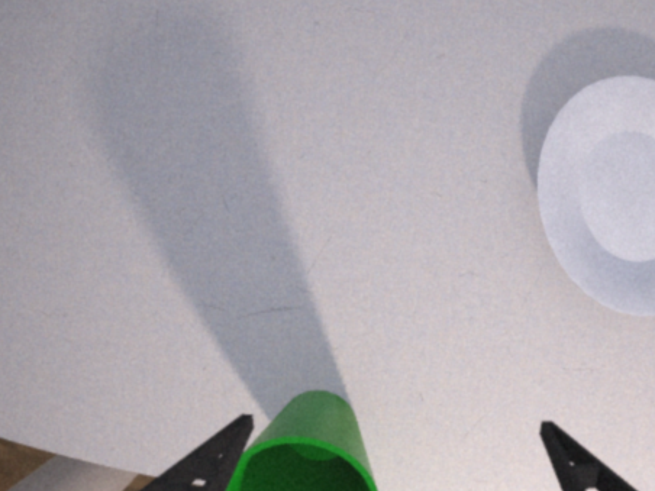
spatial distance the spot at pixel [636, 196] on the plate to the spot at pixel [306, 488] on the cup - 284 millimeters.
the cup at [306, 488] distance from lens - 267 millimeters.
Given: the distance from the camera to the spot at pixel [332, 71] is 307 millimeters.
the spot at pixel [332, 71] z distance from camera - 307 millimeters.
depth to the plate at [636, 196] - 288 millimeters.
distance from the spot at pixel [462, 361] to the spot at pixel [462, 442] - 56 millimeters.
